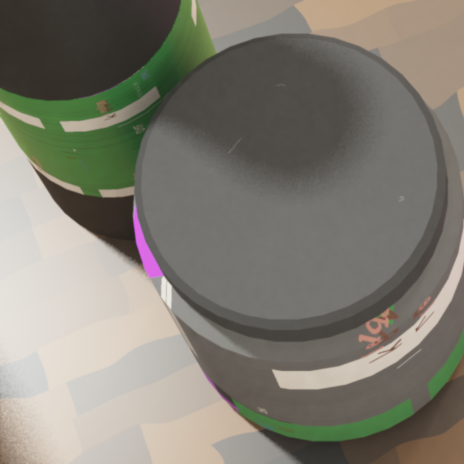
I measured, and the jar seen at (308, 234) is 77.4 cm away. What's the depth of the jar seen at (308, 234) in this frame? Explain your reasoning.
Distance from the camera ≈ 77.4 cm (given)
So the depth is 77.4 cm.
